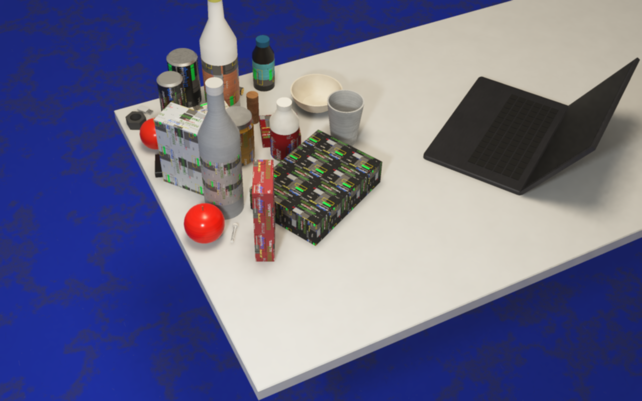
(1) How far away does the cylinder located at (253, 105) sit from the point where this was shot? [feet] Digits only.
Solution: 5.7
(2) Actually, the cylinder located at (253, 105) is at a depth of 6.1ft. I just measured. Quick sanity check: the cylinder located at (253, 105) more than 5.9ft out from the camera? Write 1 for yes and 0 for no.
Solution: 1
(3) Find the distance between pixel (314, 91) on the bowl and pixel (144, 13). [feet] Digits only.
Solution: 6.4
